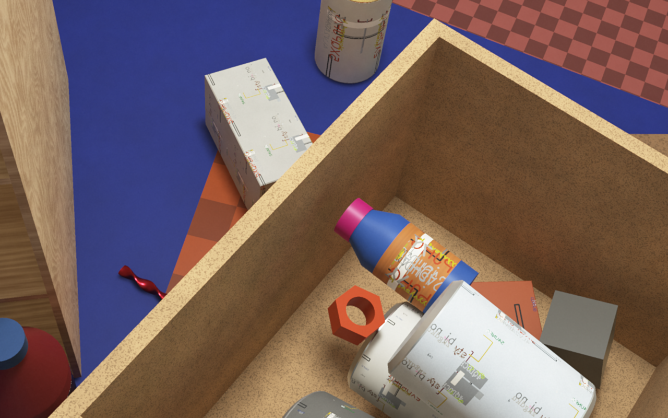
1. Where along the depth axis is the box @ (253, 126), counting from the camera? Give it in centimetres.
It's 84.6 centimetres away.
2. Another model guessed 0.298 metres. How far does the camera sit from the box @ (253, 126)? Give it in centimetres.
84.6 centimetres, roughly.
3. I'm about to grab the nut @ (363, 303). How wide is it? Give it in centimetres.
Close to 4 centimetres.
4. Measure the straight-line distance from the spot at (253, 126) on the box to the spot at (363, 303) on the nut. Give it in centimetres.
Just about 24.7 centimetres.
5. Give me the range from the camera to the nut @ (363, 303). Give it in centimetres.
Its depth is about 65.9 centimetres.
